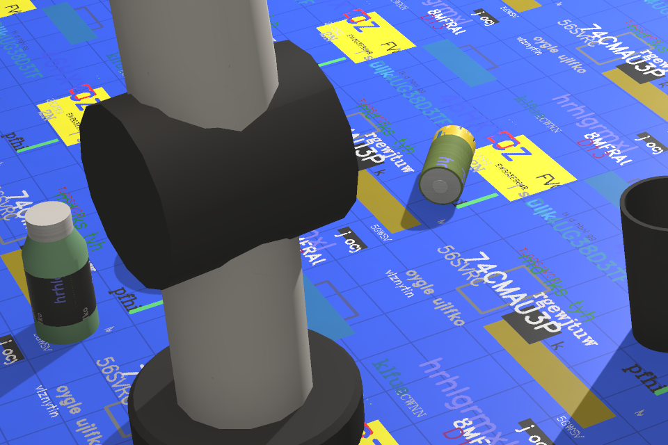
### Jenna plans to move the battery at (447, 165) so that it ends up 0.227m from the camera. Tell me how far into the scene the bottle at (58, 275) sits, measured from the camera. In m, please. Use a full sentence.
The z-distance from the camera to the bottle at (58, 275) is 1.211m.

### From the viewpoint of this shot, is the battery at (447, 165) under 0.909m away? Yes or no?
No

